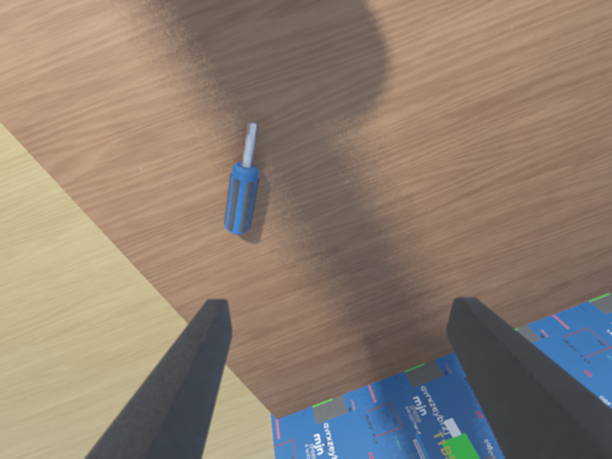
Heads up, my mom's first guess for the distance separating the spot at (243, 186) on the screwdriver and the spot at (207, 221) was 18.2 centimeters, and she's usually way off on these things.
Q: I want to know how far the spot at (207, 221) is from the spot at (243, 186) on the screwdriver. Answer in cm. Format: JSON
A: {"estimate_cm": 6.5}
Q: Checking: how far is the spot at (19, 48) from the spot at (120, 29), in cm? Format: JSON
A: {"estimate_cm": 6.6}
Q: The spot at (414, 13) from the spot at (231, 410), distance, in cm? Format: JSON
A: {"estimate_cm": 258.2}
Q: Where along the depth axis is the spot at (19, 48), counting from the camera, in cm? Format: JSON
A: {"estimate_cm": 19.2}
